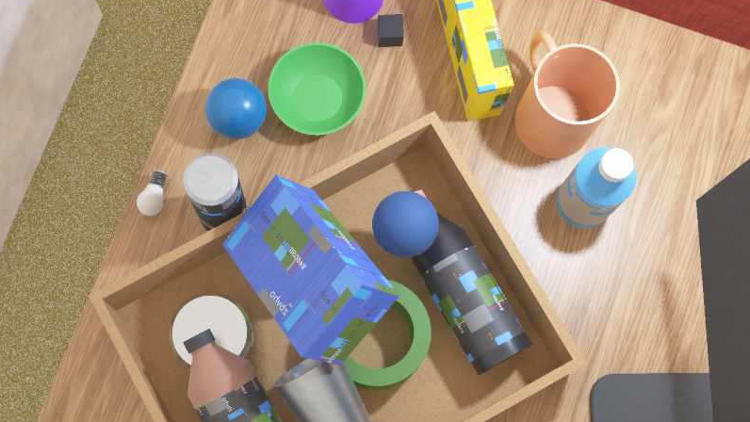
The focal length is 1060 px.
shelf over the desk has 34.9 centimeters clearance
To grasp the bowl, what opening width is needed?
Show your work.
Distance ≈ 115.7 cm
Edge pixels: (269, 88), (365, 88)
Span in pixels = 365 − 269 = 96 px
Physical span = distance × span in pixels ÷ focal length = 115.7 × 96 ÷ 1060 = 10.5 cm
